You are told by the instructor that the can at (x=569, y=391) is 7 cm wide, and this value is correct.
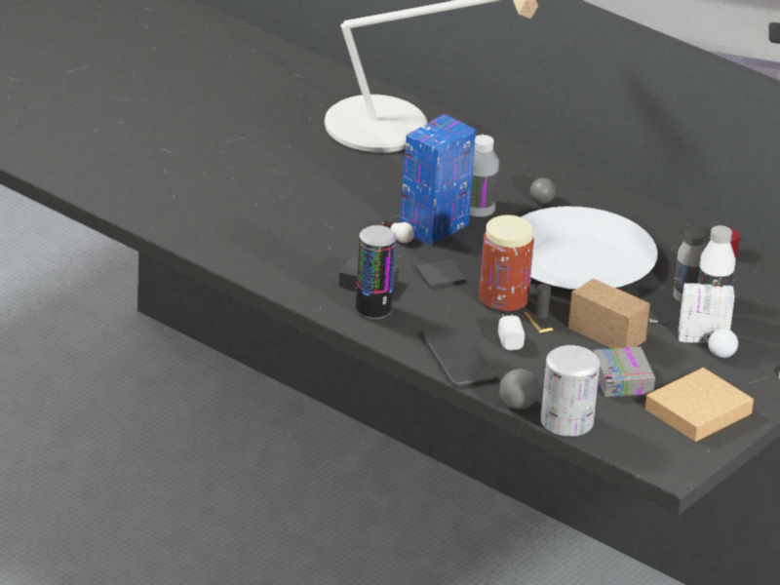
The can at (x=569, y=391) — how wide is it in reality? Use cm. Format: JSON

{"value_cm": 7}

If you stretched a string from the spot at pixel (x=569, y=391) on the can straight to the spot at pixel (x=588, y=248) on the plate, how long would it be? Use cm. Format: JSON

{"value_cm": 50}

